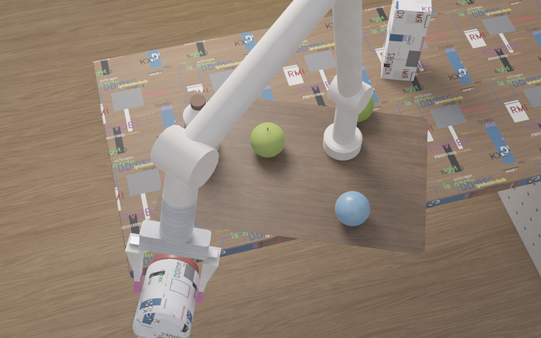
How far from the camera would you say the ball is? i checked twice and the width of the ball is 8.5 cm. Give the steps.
Physical size = 8.5 cm (from the question)
Opposite edges: (338, 198), (366, 218)
Size in the image = √((366 − 338)² + (218 − 198)²) = 34 px
Focal length ≈ 710 px
Distance = focal length × physical size ÷ size in the image = 710 × 8.5 ÷ 34 = 177.5 cm
